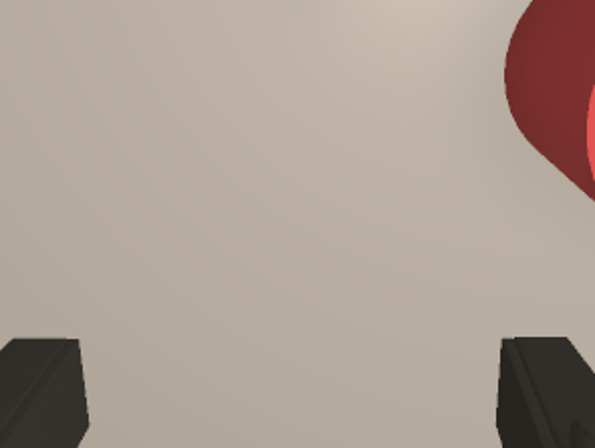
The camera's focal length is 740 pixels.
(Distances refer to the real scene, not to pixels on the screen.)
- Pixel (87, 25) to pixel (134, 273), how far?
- 0.109 m
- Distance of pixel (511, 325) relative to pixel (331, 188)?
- 0.106 m
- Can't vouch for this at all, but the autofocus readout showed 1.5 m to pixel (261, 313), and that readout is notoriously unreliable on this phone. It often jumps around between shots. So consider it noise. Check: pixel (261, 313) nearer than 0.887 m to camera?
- Yes
